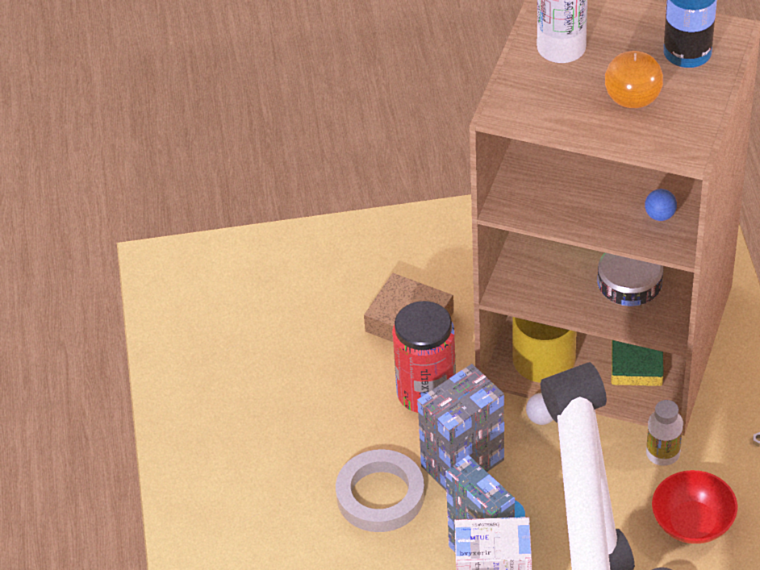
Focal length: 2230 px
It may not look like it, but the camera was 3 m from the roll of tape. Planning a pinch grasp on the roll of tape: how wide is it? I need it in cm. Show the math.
Depth = 300.0 cm (your figure)
Edges: (336, 490), (423, 490)
Size in pixels = 423 - 336 = 87 px
Physical size = depth * size in pixels / focal length = 300.0 * 87 / 2230 = 11.7 cm
